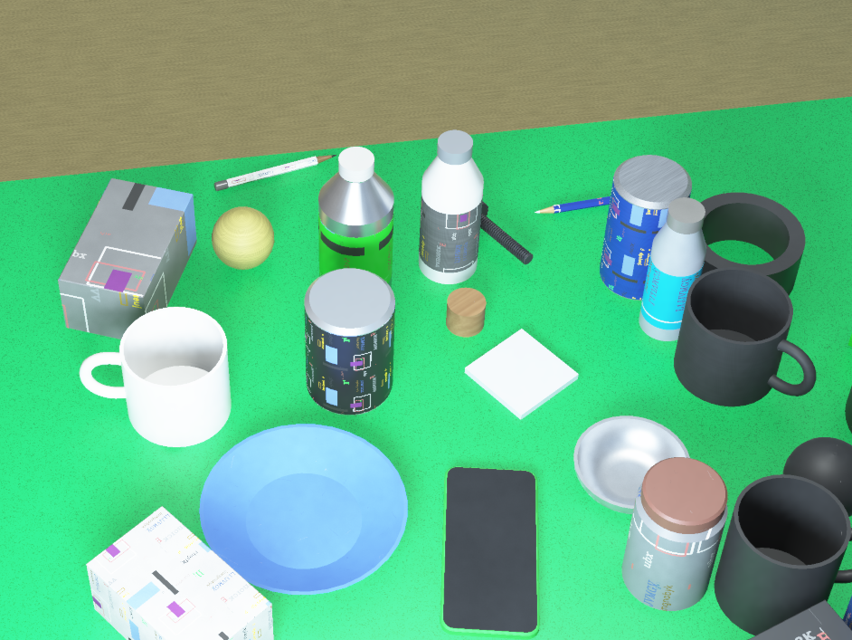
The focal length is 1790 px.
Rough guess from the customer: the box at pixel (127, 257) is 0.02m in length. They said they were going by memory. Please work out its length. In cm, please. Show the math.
Distance from the camera ~ 158.7 cm
Opposite edges: (93, 333), (161, 188)
Size in pixels = sqrt((161 - 93)**2 + (333 - 188)**2) = 160 px
Real size = distance from the camera * size in pixels / focal length = 158.7 * 160 / 1790 = 14.2 cm
